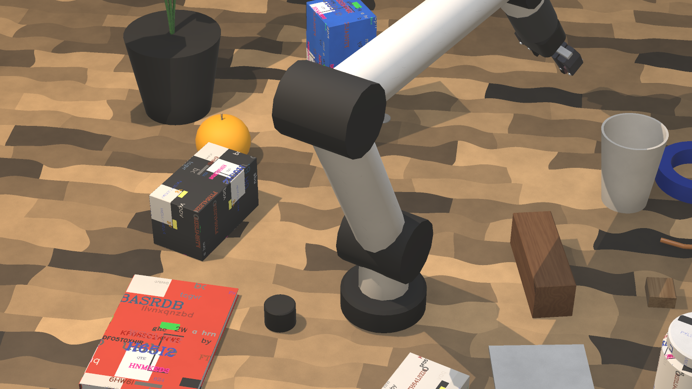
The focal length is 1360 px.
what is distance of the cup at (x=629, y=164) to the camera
1.69 metres
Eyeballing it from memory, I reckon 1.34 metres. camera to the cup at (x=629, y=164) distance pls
1.69 metres
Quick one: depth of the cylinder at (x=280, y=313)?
1.55 metres
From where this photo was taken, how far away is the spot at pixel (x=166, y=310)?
1.58 metres
